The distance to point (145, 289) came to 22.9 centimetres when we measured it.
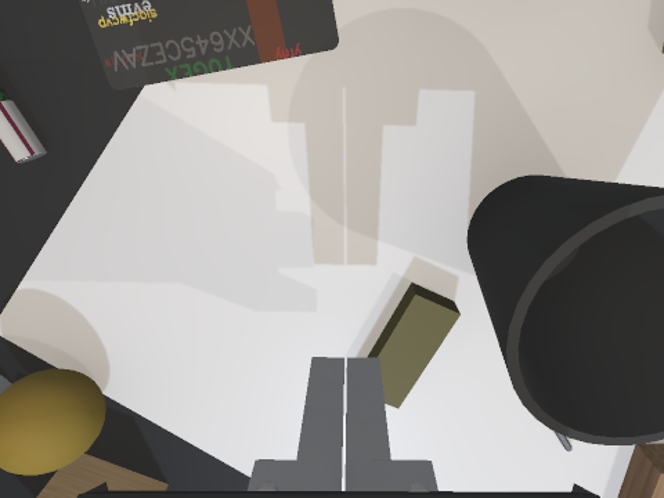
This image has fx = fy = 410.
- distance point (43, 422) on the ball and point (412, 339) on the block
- 18.8 centimetres
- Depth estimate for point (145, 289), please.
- 22.9 centimetres
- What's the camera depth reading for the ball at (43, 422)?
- 20.8 centimetres
